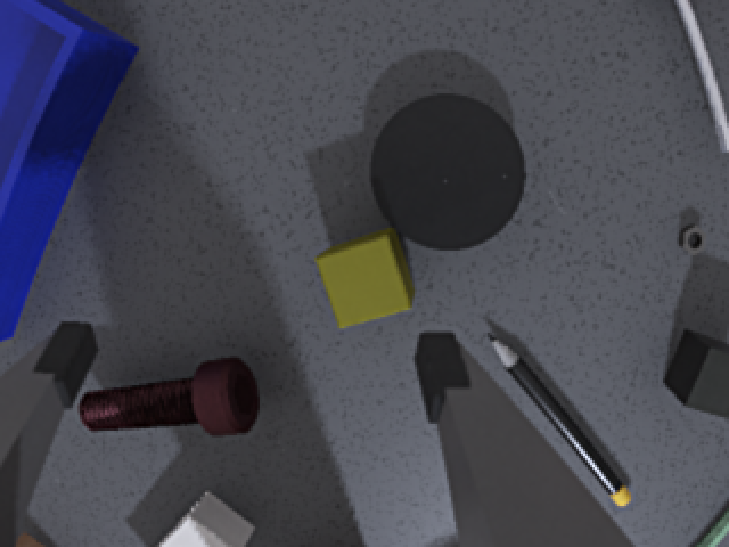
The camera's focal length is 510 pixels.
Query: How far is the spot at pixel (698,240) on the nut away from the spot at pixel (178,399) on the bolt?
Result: roughly 21cm
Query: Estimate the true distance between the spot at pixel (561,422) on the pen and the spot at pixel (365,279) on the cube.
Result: I'd say 9.6cm.
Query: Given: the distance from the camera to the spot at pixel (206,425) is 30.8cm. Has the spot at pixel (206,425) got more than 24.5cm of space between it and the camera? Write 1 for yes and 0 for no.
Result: 1
